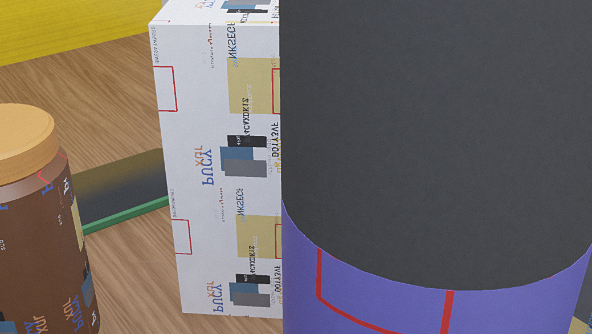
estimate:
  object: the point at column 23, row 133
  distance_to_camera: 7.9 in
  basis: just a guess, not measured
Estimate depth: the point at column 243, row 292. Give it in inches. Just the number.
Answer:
13.7
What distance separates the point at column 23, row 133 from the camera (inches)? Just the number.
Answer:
10.3
